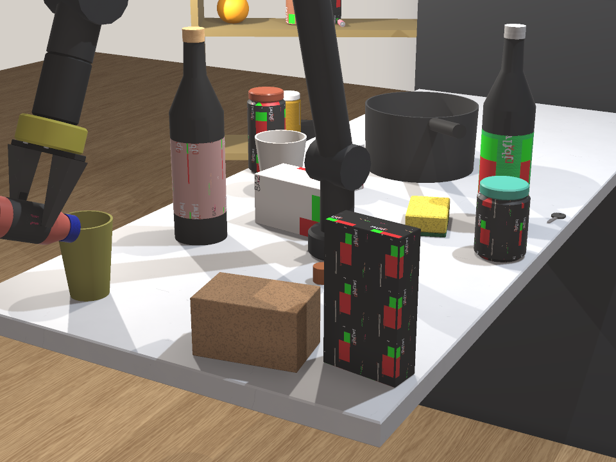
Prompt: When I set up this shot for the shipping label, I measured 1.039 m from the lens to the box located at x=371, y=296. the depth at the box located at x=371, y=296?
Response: The stated value is 1.039 m.

